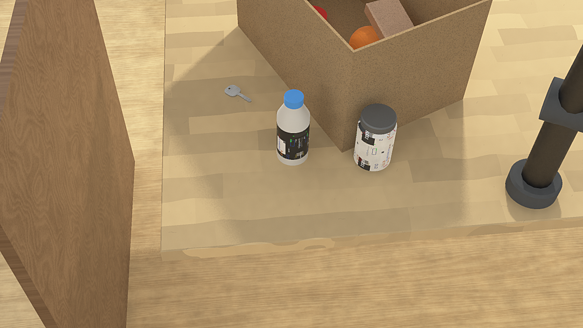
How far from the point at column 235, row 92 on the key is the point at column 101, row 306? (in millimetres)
601 mm or so.
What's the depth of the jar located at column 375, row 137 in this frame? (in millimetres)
1034 mm.
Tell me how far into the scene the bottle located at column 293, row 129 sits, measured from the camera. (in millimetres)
It's 1040 mm away.
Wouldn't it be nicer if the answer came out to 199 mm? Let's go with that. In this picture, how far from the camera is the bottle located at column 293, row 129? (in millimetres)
Roughly 1040 mm.
